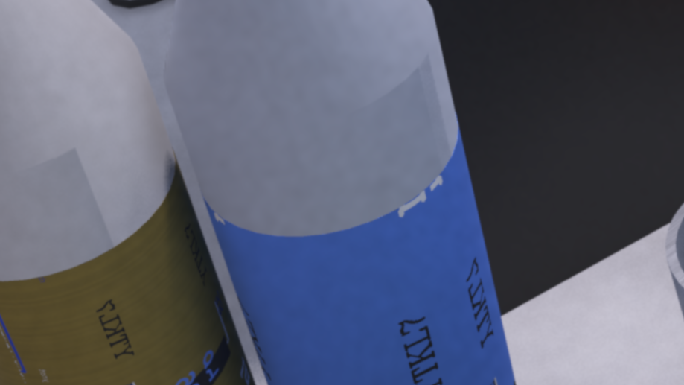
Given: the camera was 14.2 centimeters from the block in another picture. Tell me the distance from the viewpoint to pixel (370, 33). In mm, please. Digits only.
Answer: 464
